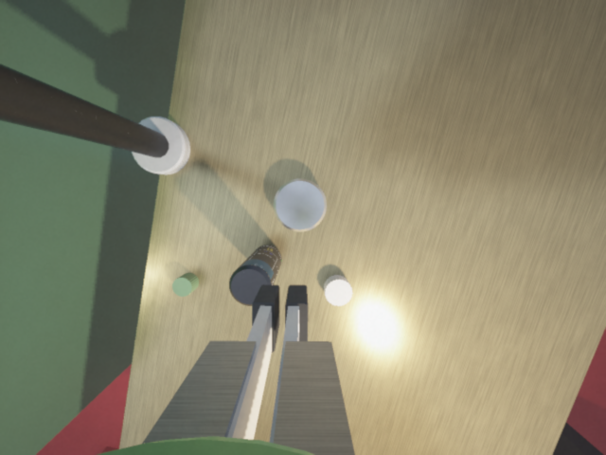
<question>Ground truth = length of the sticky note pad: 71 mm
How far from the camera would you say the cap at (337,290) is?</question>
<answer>Around 399 mm</answer>
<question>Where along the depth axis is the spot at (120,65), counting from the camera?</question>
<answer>Around 576 mm</answer>
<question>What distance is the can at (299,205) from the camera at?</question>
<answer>Around 372 mm</answer>
